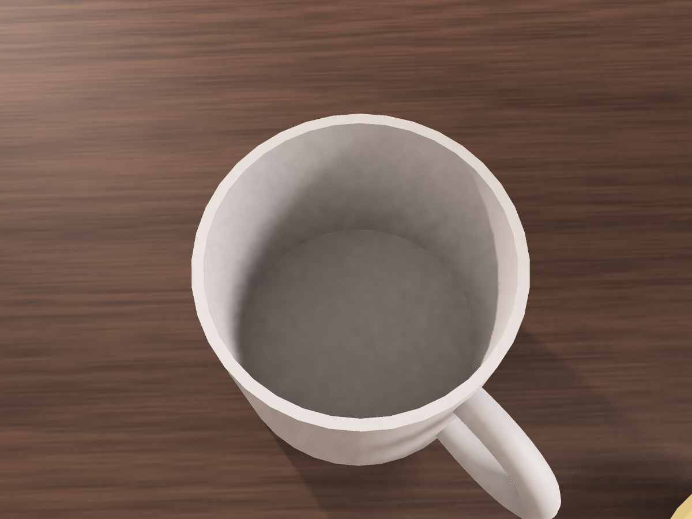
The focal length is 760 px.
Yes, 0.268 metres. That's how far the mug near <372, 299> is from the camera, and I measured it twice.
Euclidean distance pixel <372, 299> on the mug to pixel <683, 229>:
0.119 metres
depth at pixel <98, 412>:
0.259 metres
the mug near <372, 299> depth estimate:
0.268 metres
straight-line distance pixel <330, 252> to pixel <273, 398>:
0.1 metres
